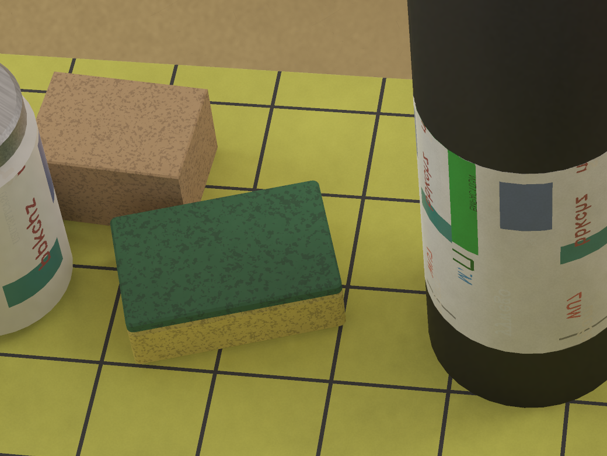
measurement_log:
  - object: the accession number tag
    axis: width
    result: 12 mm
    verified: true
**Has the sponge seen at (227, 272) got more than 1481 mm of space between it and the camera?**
Nope.

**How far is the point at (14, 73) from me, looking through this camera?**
1080 mm.

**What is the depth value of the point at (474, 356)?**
923 mm.

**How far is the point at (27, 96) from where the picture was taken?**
1070 mm.

